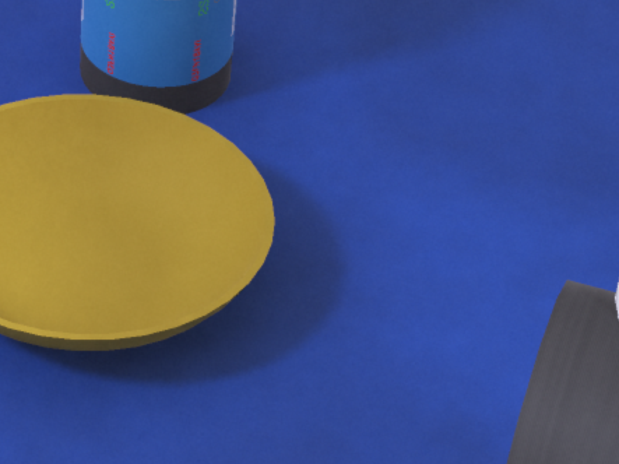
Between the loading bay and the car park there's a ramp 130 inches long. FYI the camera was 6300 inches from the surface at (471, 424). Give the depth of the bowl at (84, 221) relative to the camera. The bowl at (84, 221) sits about 39.2 inches away.
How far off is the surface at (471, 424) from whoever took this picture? It looks closer to 37 inches, so I'd double-check that 6300 inches.
